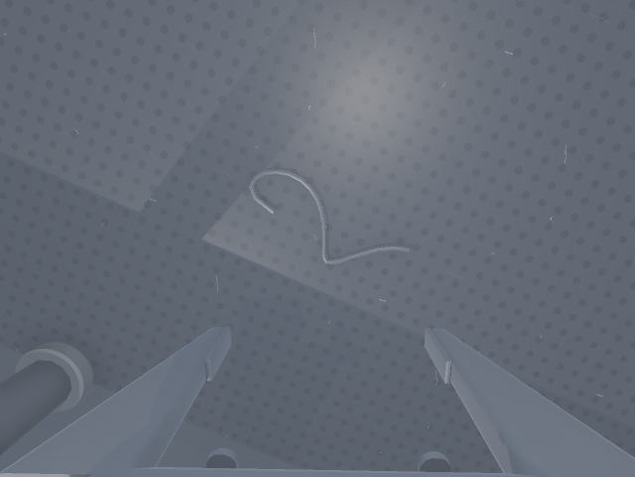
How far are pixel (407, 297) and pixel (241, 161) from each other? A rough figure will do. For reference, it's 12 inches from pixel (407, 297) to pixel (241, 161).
12 inches
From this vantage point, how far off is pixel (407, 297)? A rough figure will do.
19 inches.
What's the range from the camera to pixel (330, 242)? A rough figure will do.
The camera is 18 inches from pixel (330, 242).
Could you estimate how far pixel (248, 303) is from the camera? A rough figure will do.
19 inches.
